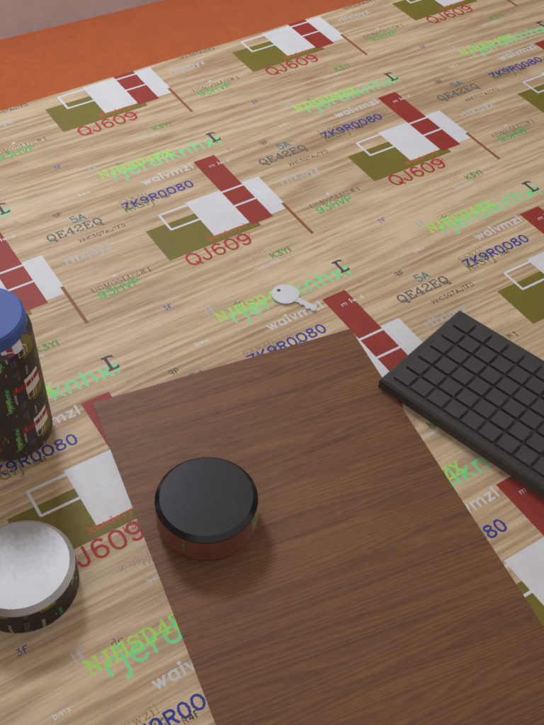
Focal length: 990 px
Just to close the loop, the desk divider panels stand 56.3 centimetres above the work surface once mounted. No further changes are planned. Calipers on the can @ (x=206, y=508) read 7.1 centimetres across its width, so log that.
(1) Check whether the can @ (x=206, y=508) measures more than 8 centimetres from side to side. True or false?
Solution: False.
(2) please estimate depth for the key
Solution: 87.3 centimetres.
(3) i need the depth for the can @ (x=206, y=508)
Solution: 68.7 centimetres.
